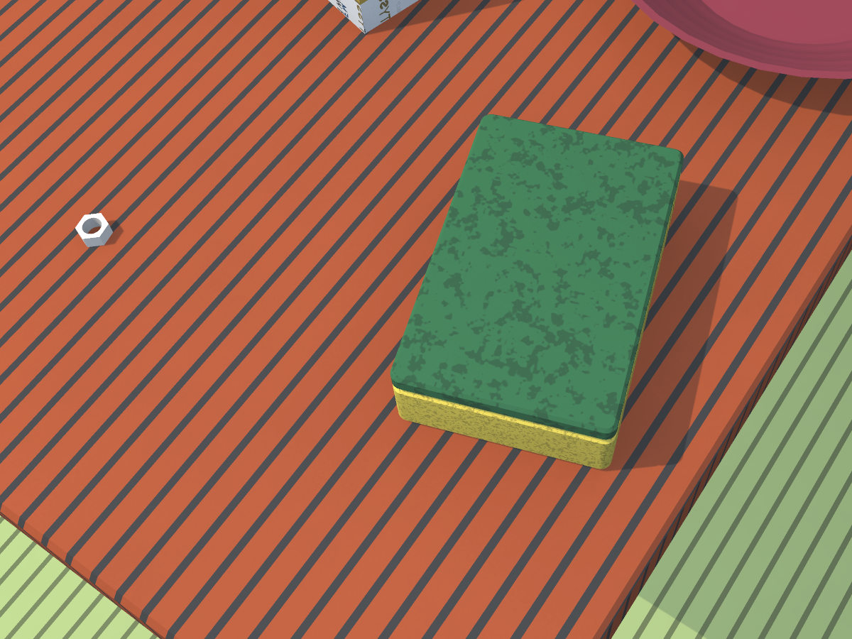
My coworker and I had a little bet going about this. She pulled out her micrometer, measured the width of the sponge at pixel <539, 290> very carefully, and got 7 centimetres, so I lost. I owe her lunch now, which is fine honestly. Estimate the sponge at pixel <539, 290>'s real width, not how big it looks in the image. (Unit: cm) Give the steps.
Real span = 7.0 cm (given)
Answer: 7.0 cm
